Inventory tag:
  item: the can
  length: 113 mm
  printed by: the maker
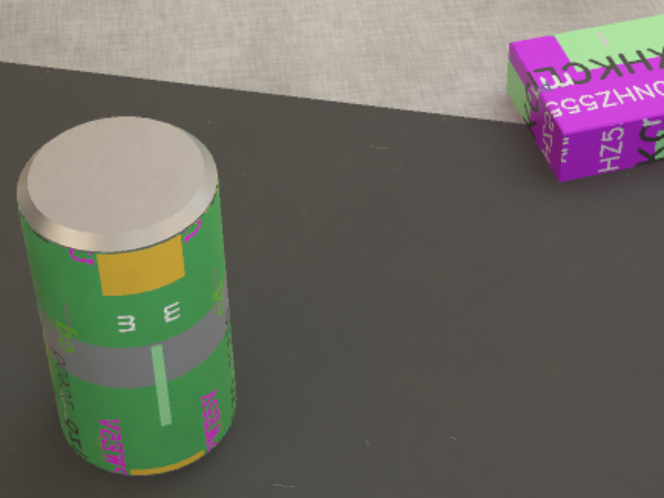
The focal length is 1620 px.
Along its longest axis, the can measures 113 mm.
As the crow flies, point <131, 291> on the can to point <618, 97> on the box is 233 mm.
